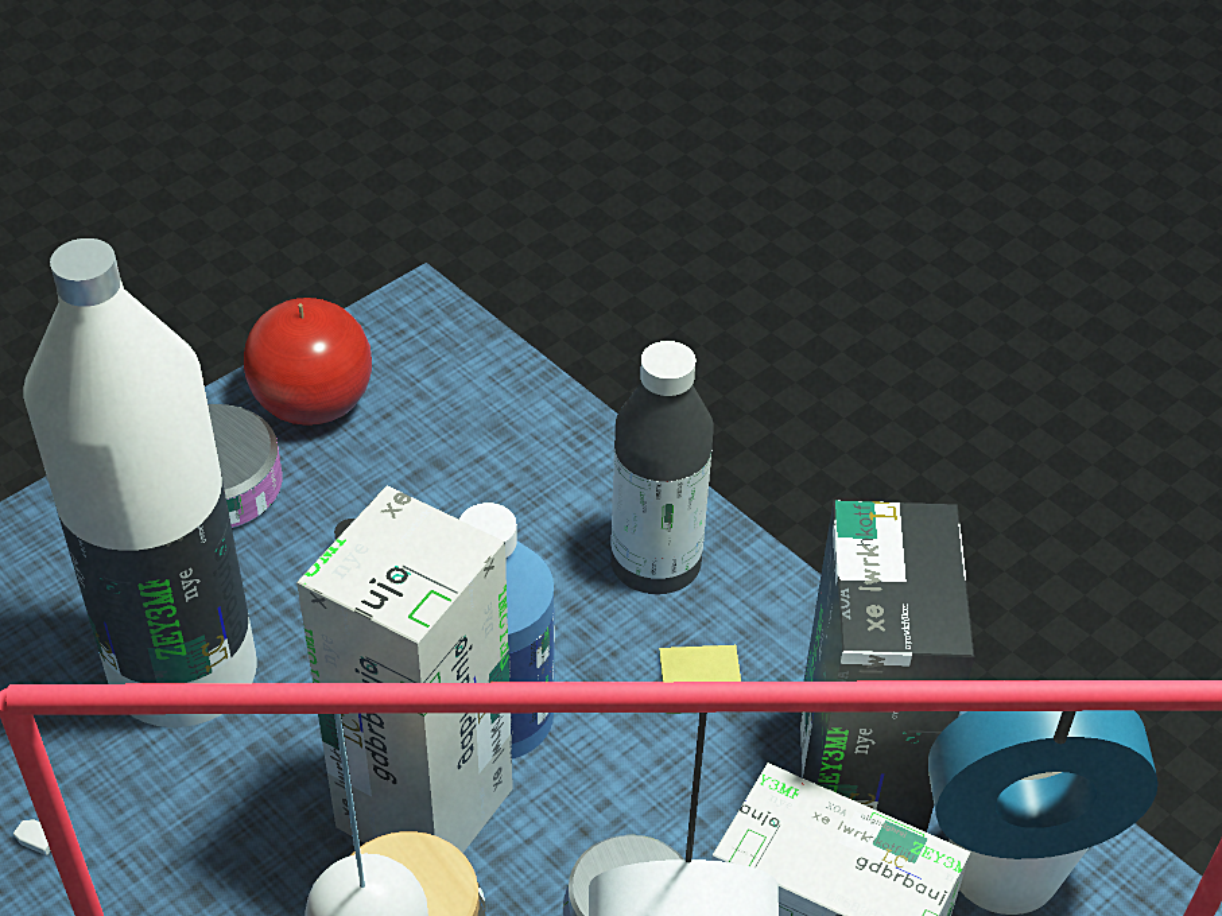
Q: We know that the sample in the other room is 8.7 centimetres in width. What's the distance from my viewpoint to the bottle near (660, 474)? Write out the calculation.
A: Real size ≈ 5.4 cm
Edges: (615, 463), (709, 471)
Size in pixels = √((709 − 615)² + (471 − 463)²) = 94 px
Focal length ≈ 1960 px
Depth = focal length × real size ÷ size in pixels = 1960 × 5.4 ÷ 94 = 112.6 cm
